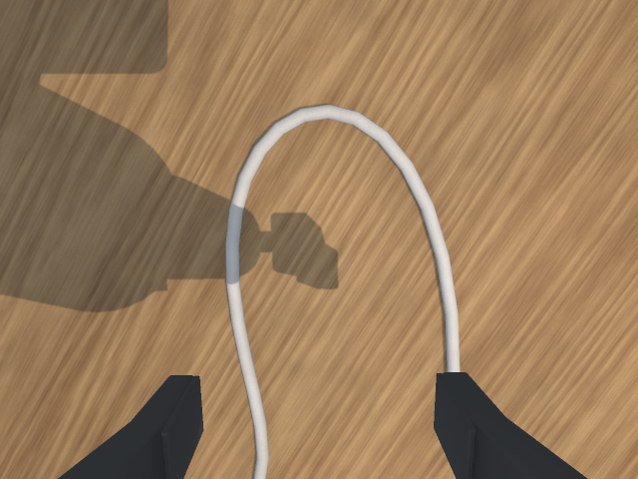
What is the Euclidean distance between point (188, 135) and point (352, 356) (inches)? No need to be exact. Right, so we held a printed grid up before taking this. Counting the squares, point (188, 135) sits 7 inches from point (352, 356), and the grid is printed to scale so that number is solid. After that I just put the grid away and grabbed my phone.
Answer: 7 inches.
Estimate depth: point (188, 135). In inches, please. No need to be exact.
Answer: Approx. 10 inches.
